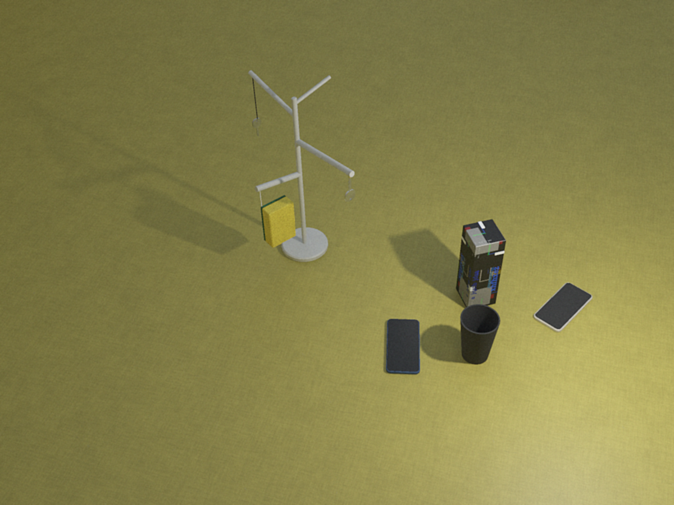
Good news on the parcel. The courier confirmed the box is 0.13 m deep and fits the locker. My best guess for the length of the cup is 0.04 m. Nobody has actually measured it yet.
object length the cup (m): 0.12
